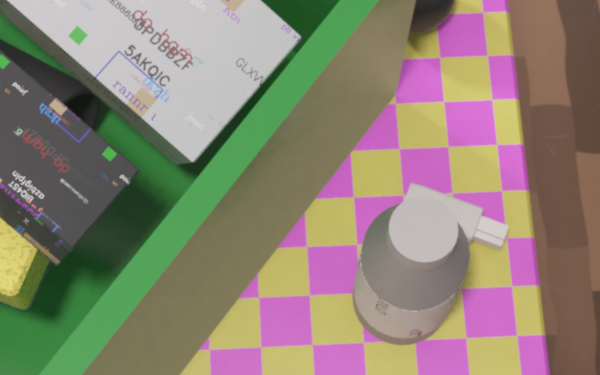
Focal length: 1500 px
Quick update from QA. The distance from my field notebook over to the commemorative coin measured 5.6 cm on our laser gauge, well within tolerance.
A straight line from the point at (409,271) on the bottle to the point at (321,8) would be 14.6 cm long.
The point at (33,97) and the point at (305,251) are 19.3 cm apart.
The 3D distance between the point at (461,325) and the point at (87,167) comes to 22.6 cm.
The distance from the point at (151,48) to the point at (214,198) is 9.6 cm.
